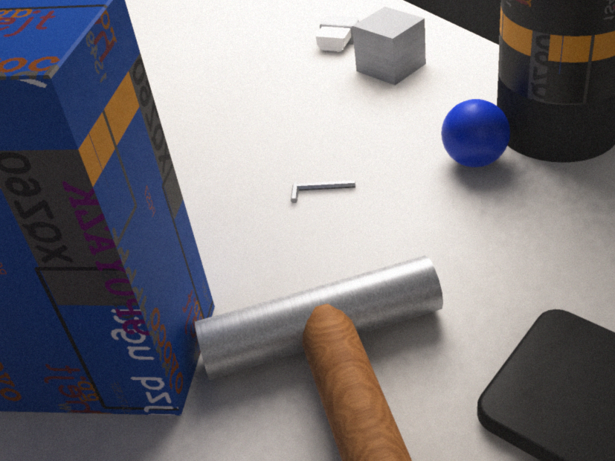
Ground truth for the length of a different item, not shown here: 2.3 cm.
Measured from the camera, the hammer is 31 cm away.
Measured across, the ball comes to 3.8 cm.
